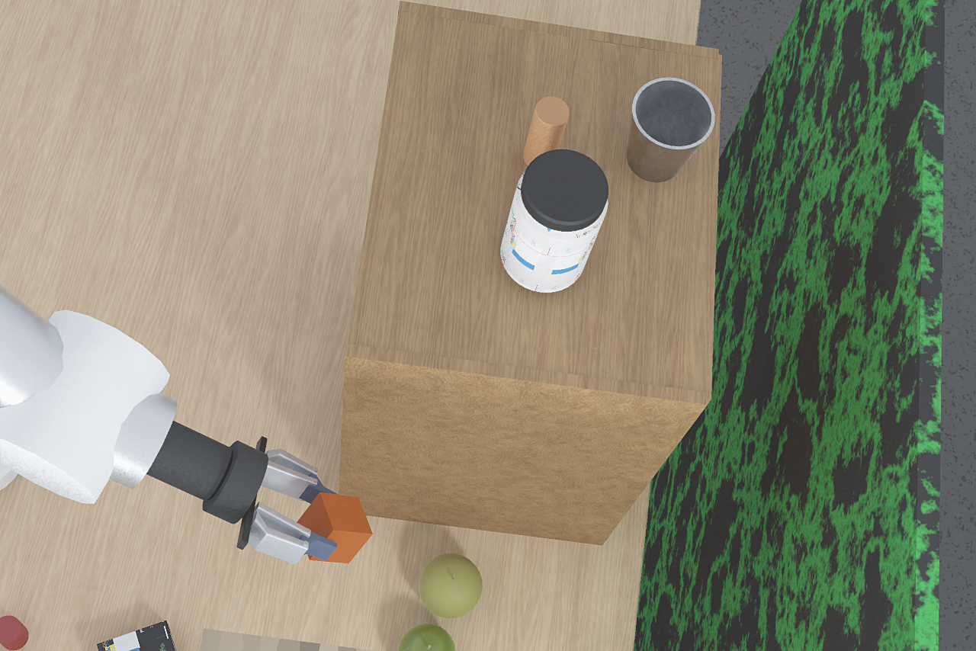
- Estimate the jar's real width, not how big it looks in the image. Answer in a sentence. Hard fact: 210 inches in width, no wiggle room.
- That 210 inches doesn't fit this picture. I'd estimate 2.8 inches.
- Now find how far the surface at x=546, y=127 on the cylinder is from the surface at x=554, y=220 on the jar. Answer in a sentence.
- It comes to 5.2 inches.
